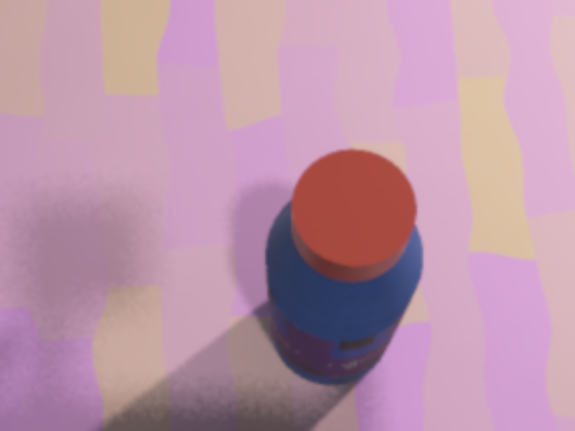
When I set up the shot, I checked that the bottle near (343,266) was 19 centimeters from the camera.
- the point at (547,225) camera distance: 31 centimeters.
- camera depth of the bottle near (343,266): 19 centimeters.
